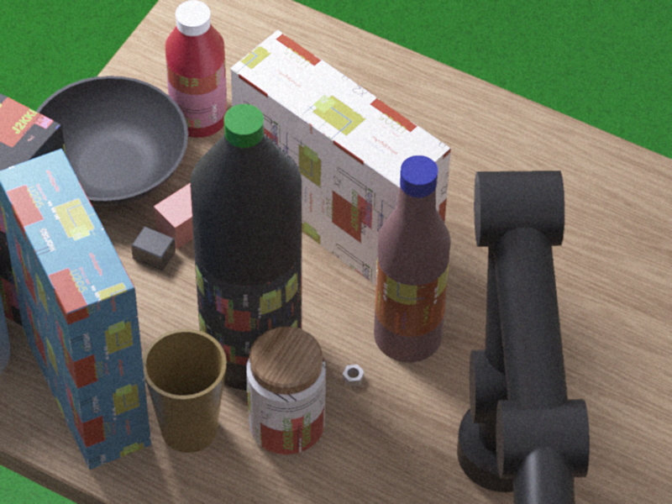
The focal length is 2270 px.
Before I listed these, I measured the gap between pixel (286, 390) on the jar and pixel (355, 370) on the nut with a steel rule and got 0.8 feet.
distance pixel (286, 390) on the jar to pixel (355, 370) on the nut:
0.8 feet
